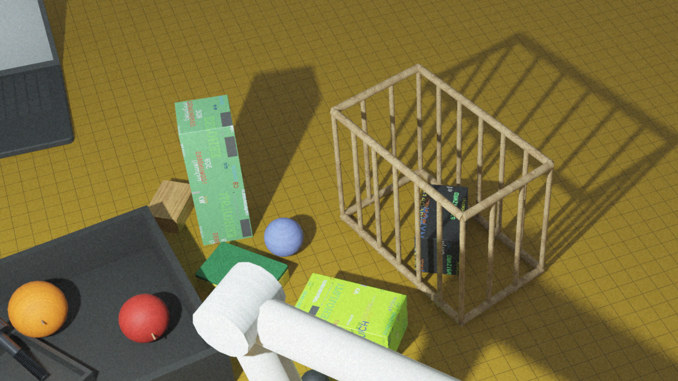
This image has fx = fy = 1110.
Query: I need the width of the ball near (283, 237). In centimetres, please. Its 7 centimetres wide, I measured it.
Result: 7 cm
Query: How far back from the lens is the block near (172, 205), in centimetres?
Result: 211 cm
